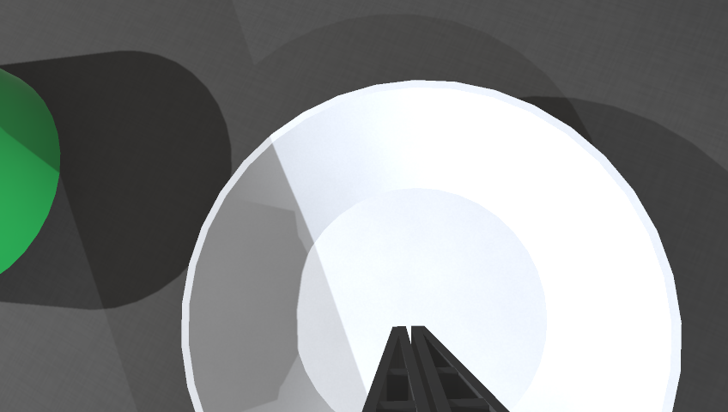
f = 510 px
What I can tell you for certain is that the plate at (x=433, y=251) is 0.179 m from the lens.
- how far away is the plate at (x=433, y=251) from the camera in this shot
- 0.179 m
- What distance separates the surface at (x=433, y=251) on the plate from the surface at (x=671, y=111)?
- about 0.096 m
